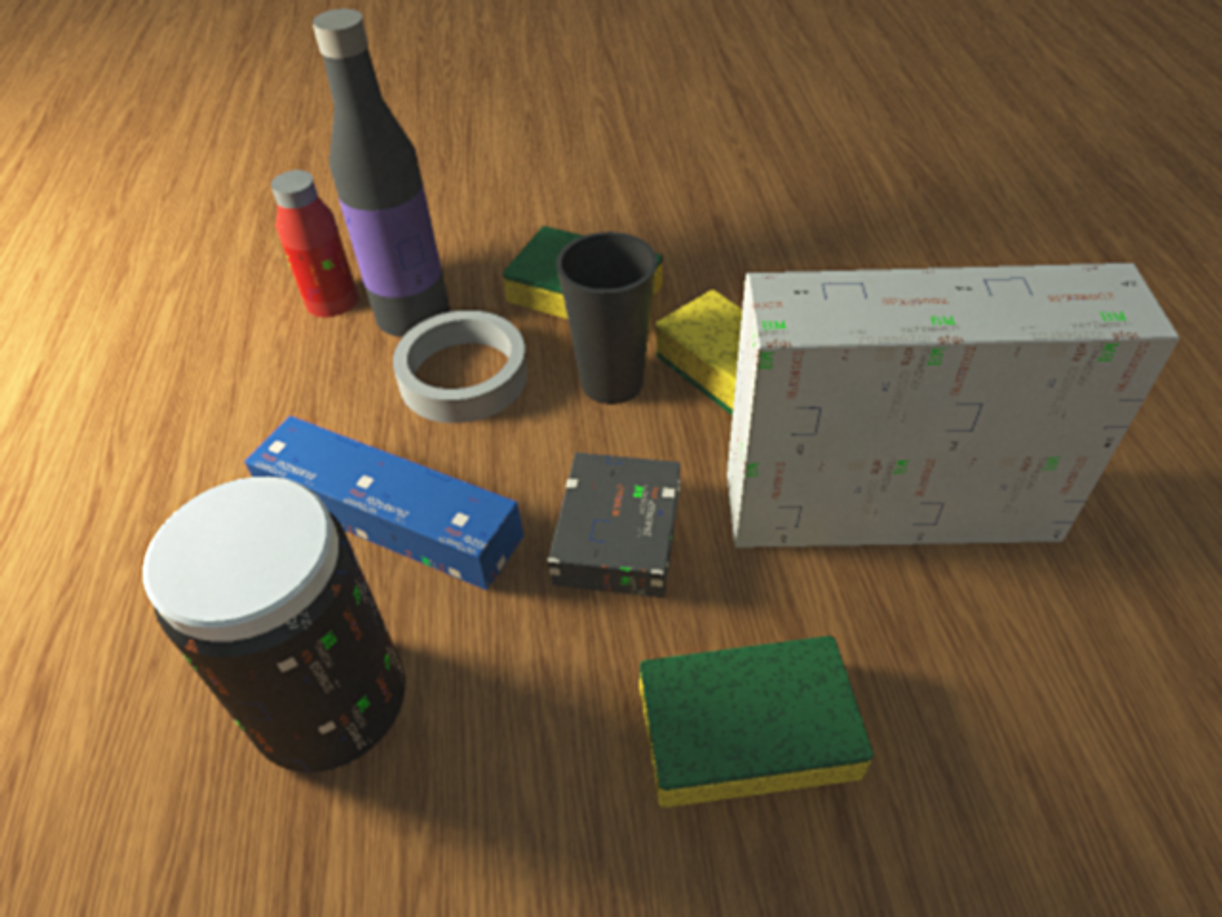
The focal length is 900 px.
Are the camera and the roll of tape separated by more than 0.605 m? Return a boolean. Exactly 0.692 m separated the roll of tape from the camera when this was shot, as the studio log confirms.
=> true
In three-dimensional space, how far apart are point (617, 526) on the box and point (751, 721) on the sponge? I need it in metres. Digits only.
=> 0.143
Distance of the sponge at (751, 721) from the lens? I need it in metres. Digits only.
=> 0.458
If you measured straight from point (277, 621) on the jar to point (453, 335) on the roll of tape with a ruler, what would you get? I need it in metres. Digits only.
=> 0.354
